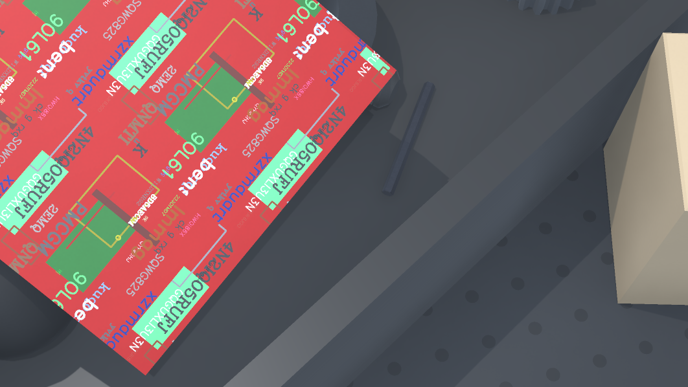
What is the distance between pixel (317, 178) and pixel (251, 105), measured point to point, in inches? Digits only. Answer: 3.2
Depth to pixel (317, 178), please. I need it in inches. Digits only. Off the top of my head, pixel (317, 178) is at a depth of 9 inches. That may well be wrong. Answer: 17.4
